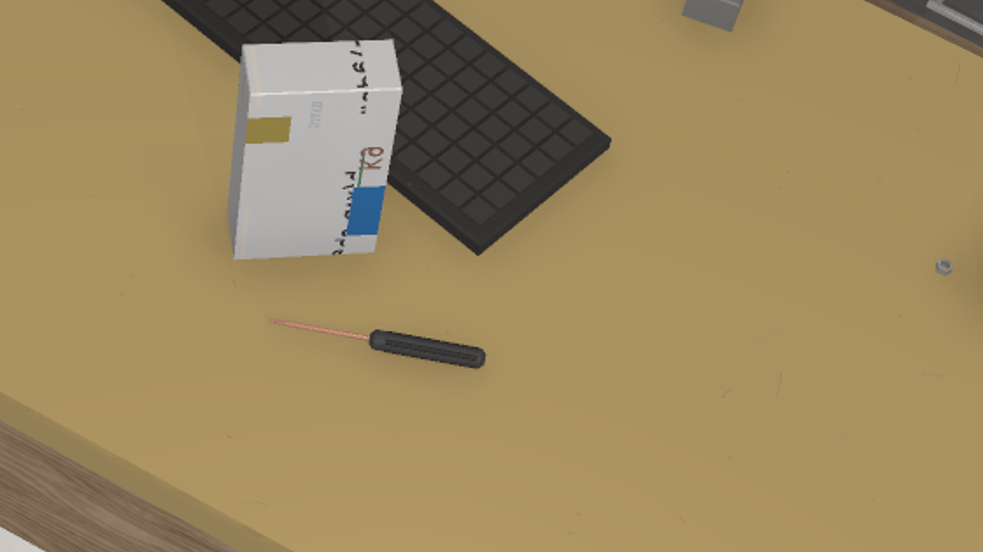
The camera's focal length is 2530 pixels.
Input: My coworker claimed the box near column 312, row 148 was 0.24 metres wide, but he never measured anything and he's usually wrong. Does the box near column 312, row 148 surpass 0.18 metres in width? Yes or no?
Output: no
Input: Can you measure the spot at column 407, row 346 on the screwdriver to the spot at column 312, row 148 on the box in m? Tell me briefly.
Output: Around 0.14 metres.
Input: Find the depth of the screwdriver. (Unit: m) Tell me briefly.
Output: Close to 1.53 metres.
